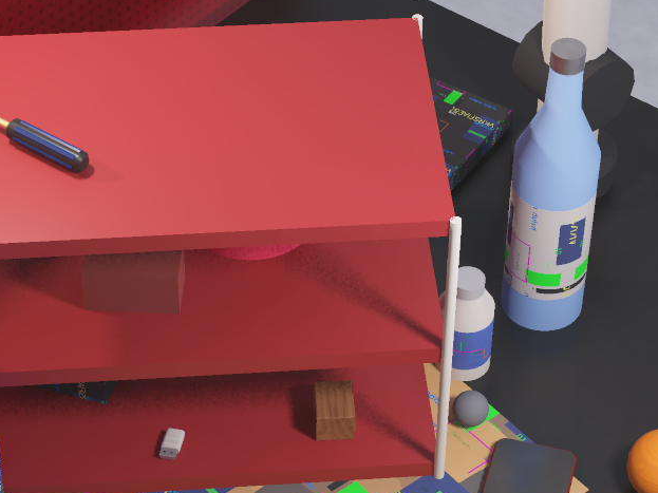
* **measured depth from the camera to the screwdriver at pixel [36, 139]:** 1.7 meters
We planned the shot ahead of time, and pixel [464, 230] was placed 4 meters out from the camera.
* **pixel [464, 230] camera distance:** 4 meters
